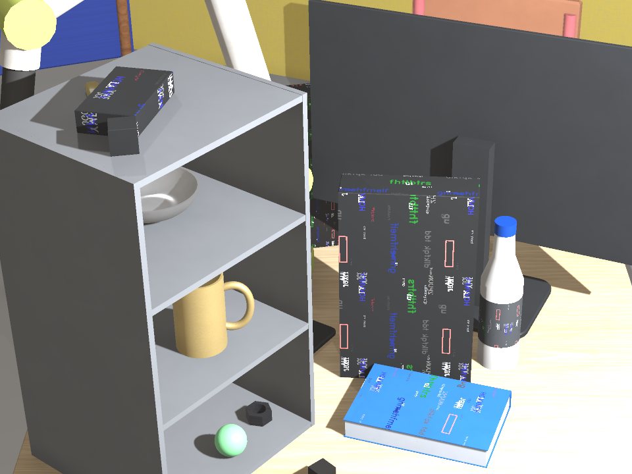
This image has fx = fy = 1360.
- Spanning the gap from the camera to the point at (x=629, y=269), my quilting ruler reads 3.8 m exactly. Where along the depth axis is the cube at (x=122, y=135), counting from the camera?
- about 1.48 m
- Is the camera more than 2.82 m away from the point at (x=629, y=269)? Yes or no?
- yes
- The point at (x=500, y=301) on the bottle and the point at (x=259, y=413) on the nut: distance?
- about 0.37 m
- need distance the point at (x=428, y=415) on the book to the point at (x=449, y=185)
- about 0.31 m
